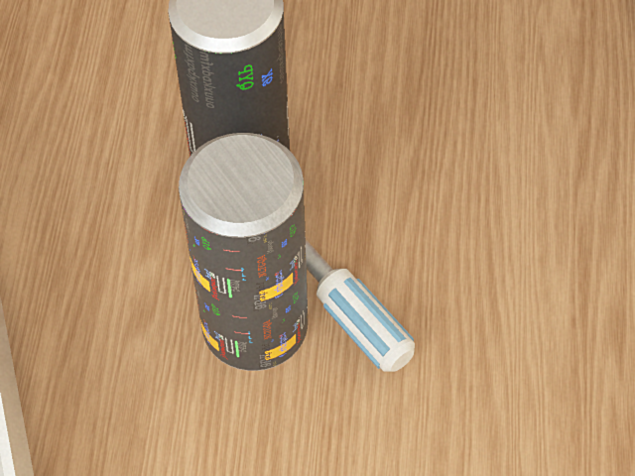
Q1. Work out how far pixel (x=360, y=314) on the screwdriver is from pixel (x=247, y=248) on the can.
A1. approx. 11.3 cm

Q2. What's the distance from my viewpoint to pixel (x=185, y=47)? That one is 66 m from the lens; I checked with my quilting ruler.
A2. That 66 m doesn't fit this picture. I'd estimate 66.3 cm.

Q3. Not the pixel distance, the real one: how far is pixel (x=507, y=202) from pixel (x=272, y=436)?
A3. approx. 18.1 cm

